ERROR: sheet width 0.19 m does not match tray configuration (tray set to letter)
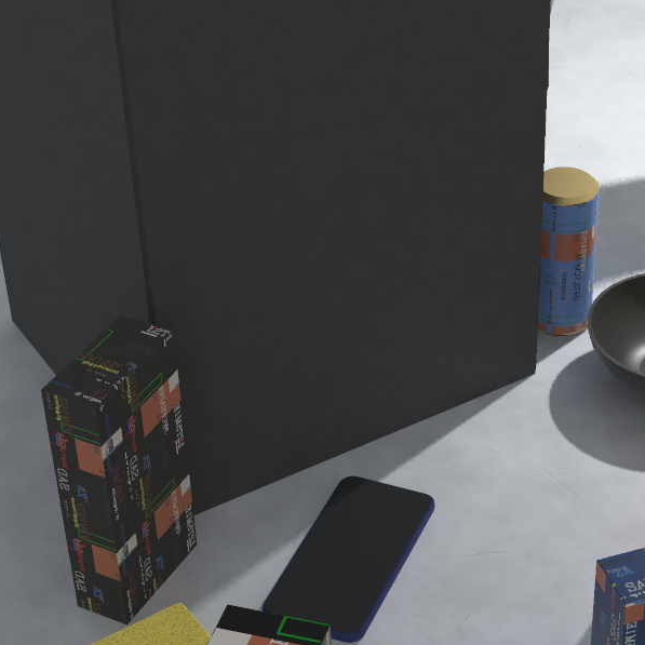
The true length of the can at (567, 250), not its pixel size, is 0.14 m.
